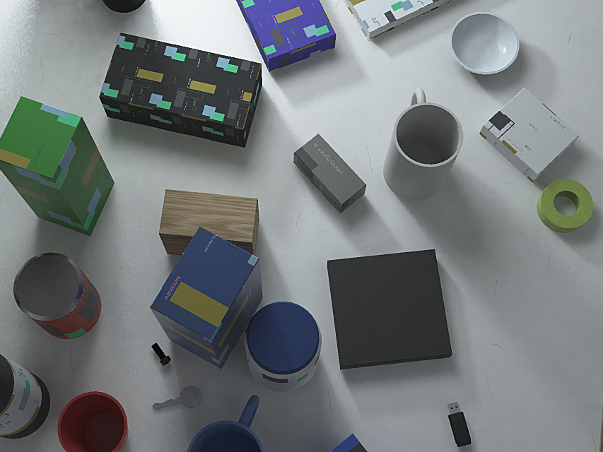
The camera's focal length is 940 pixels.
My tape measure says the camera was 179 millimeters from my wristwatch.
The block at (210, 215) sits 1040 millimeters from the camera.
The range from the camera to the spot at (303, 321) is 961 millimeters.
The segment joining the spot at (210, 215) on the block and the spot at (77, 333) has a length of 203 millimeters.
